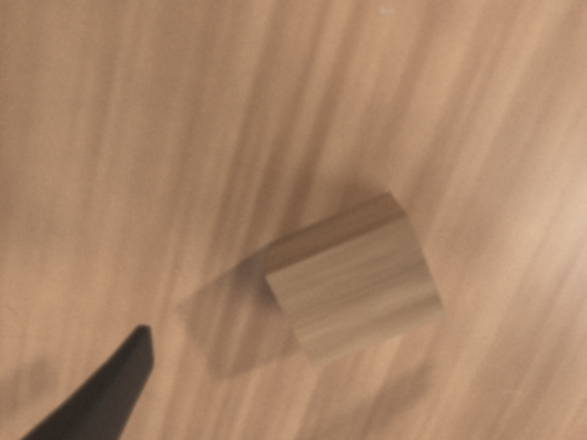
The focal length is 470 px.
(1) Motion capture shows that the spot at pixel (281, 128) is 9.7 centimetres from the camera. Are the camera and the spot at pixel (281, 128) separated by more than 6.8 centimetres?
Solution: yes
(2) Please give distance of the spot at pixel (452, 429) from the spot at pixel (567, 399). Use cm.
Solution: 3 centimetres
